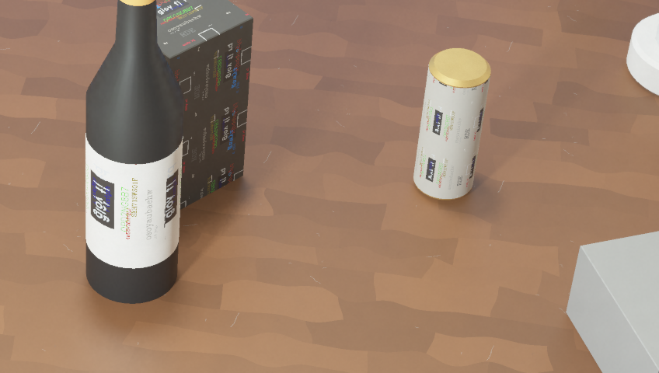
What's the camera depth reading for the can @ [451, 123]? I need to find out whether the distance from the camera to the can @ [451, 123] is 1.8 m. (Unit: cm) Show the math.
Actual size ≈ 13.9 cm
Edge pixels: (438, 199), (463, 49)
Apparent size = √((463 - 438)² + (199 - 49)²) = 152 px
Focal length ≈ 2050 px
Distance = focal length · actual size / apparent size = 2050 · 13.9 / 152 = 187.5 cm
